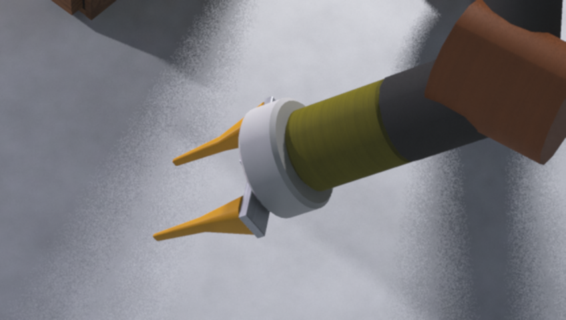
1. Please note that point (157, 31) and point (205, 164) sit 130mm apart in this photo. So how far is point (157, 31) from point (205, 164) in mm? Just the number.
130
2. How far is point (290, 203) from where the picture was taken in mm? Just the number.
1059
